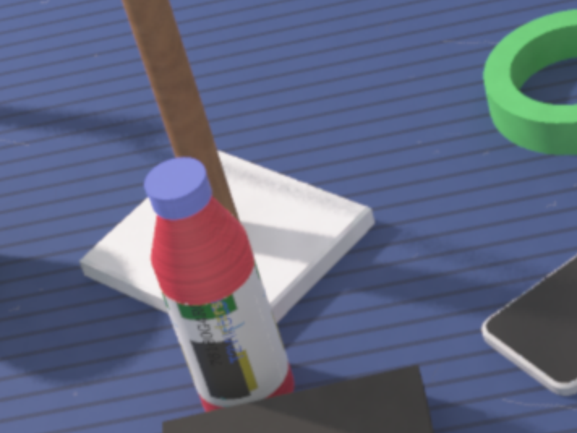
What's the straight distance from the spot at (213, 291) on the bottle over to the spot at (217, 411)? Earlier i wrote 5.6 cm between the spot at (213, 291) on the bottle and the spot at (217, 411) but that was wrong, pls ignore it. about 7.4 cm
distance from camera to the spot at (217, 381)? about 99 cm
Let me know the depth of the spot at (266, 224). about 110.3 cm
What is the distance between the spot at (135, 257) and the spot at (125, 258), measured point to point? about 0.6 cm
